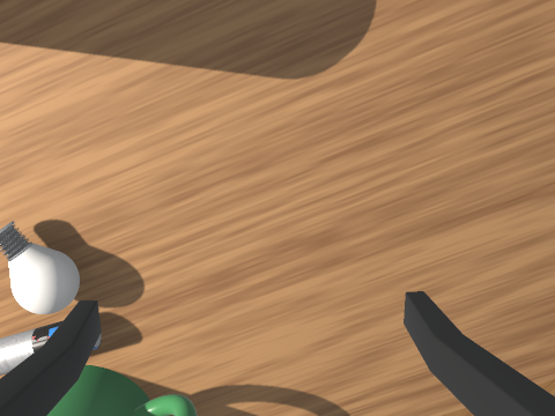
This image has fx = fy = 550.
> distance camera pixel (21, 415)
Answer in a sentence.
It's about 101 mm away.
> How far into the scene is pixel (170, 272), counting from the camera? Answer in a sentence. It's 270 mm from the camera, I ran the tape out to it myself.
No need to estimate: it's 270 mm.
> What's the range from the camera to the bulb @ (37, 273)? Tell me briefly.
238 mm from the camera.
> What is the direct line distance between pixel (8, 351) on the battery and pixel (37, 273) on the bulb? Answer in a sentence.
It comes to 54 mm.
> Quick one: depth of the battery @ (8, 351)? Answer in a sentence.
The camera is 261 mm from the battery @ (8, 351).
